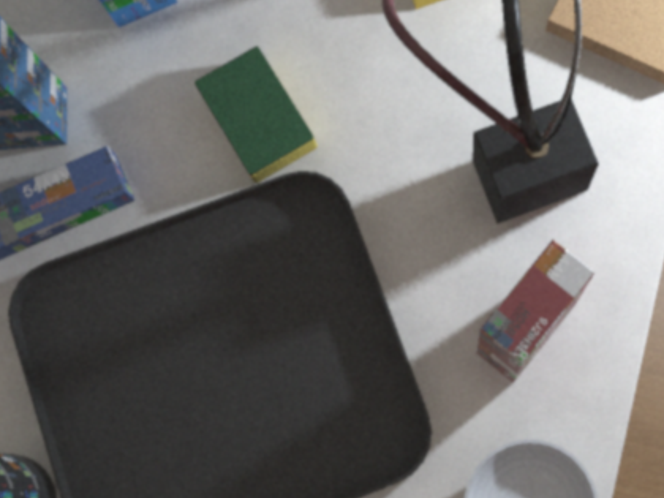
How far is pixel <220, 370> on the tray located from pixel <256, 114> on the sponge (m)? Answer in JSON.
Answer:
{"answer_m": 0.229}
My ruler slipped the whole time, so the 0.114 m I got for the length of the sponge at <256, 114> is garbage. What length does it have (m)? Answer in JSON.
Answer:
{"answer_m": 0.108}
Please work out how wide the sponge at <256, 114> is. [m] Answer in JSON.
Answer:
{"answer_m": 0.065}
